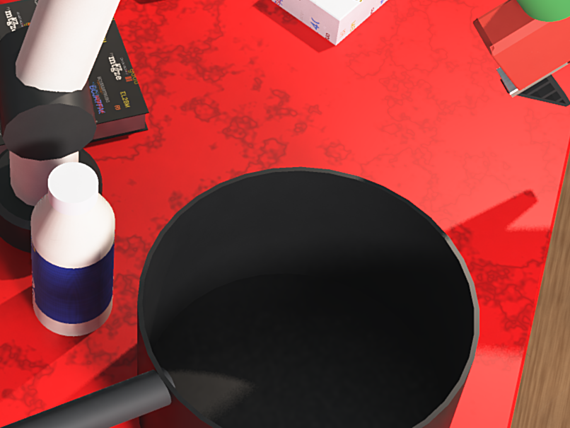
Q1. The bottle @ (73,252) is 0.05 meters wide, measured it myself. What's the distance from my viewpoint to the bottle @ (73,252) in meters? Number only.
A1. 1.27

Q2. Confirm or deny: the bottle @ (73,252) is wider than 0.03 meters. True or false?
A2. true

